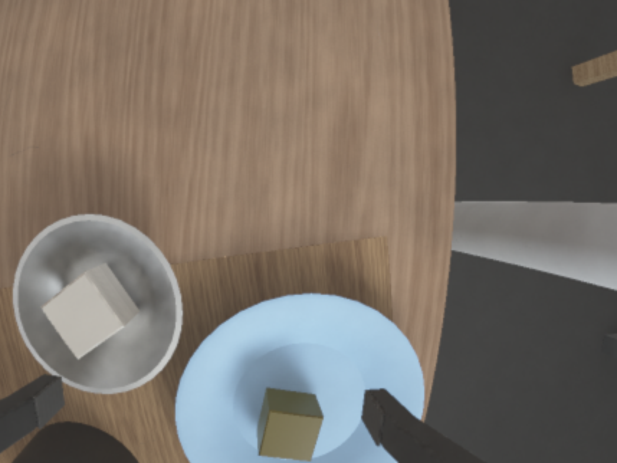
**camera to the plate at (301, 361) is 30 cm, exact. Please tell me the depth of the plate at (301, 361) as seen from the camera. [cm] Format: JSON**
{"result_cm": 30}

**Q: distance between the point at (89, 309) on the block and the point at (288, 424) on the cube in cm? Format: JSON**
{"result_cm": 15.7}

